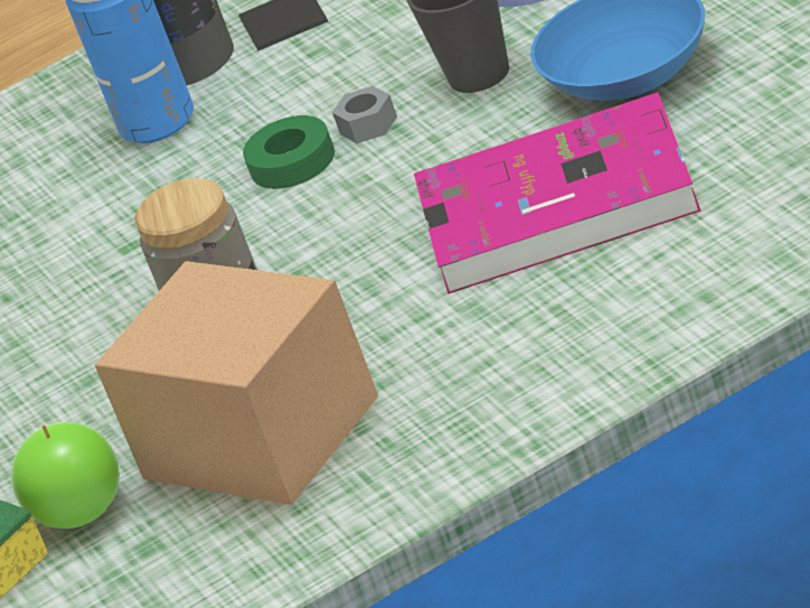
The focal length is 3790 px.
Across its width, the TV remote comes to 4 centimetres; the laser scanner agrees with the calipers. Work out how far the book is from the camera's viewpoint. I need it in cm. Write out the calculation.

True size ≈ 18.1 cm
Endpoints: (429, 233), (680, 151)
Size in pixels = sqrt((680 - 429)^2 + (233 - 151)^2) = 264 px
Depth = focal length * true size / size in pixels = 3790 * 18.1 / 264 = 259.8 cm
